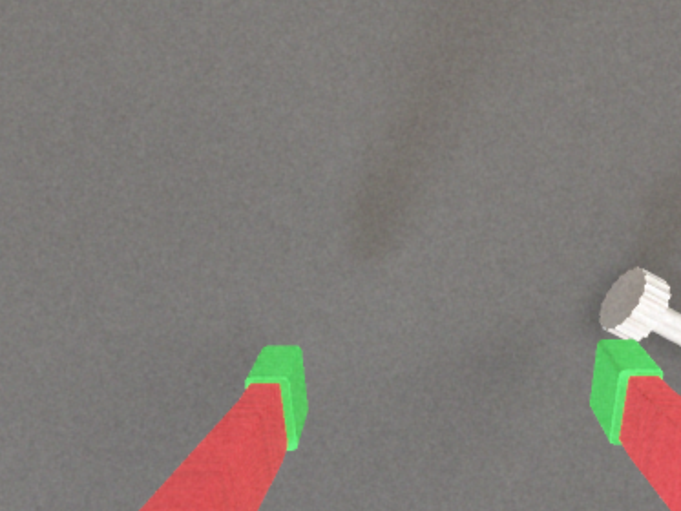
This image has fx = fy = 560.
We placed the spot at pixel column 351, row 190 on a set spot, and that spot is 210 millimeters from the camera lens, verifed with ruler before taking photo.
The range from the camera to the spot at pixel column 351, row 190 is 210 millimeters.
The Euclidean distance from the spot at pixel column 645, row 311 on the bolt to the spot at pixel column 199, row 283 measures 167 millimeters.
